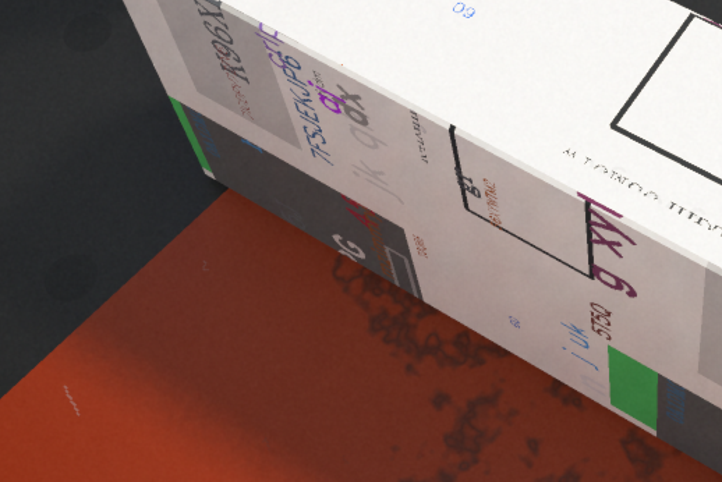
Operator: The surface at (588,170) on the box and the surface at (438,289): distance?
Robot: 79 millimeters
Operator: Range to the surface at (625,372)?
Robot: 286 millimeters
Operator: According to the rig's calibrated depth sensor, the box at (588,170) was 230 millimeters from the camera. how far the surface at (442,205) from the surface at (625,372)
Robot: 45 millimeters
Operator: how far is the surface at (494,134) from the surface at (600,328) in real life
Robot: 48 millimeters
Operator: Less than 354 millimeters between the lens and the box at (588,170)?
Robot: yes
